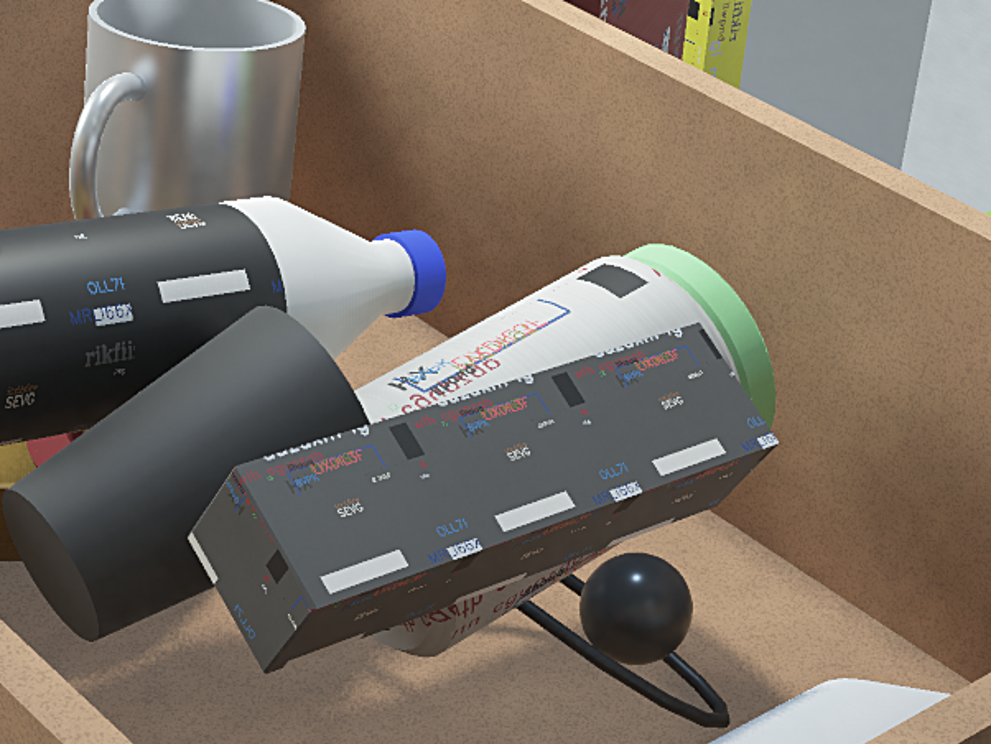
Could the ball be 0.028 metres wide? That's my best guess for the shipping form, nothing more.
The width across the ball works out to 0.039 metres.
